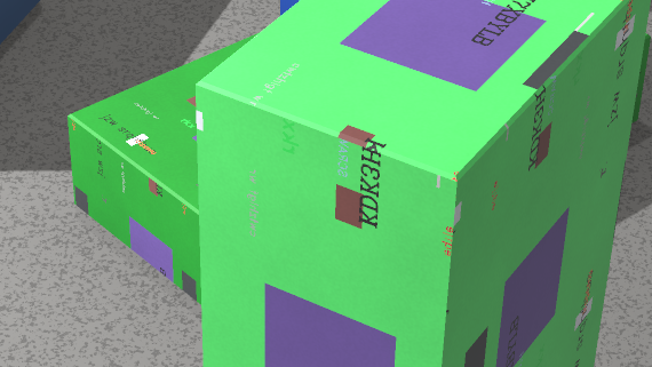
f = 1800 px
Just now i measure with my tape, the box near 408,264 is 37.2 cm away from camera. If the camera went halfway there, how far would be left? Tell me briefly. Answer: That would be 18.6 cm.
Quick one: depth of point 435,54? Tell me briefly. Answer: That's 38.9 cm.
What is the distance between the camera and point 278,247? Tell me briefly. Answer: That's 39.1 cm.
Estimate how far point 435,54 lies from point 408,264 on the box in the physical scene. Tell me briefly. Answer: It comes to 4.8 cm.
